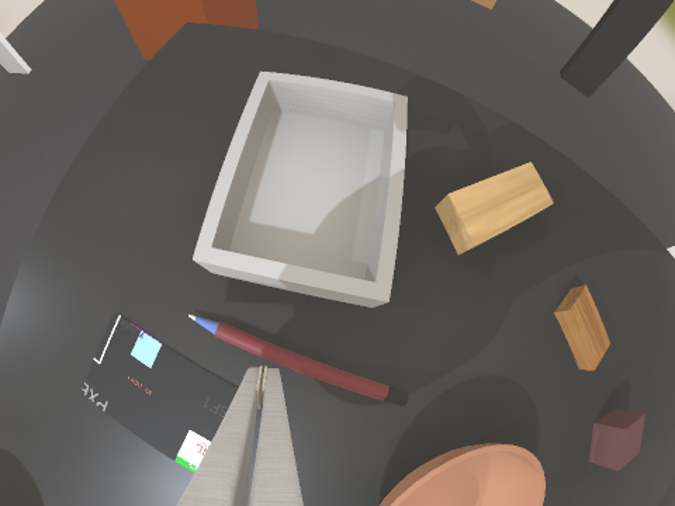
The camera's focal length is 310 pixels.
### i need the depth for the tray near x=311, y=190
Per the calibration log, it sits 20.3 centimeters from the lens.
20.3 centimeters

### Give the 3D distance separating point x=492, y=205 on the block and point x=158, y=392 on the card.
about 25.9 centimeters

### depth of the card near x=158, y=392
about 15.9 centimeters

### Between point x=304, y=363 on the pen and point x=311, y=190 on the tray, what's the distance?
about 11.2 centimeters

